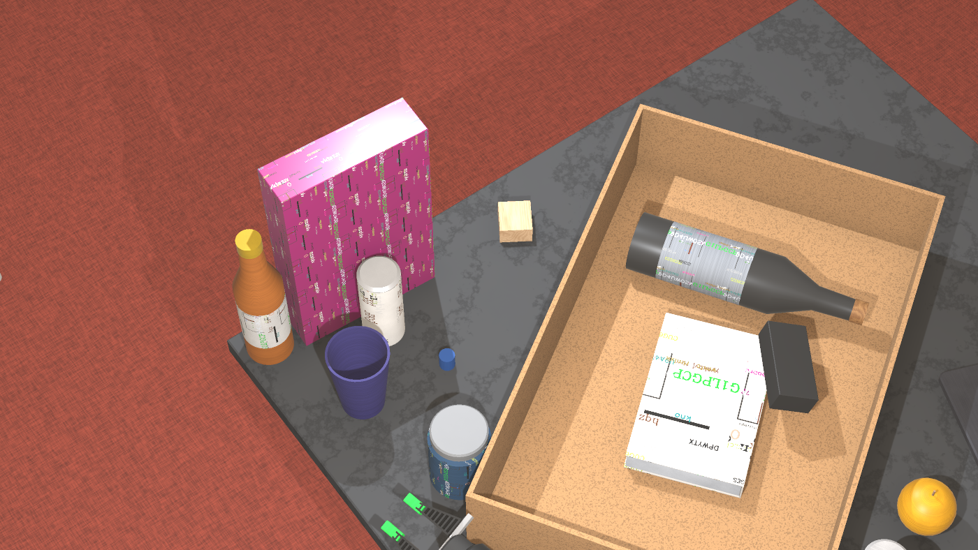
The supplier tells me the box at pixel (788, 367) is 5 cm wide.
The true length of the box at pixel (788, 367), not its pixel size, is 10 cm.
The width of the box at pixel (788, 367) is 5 cm.
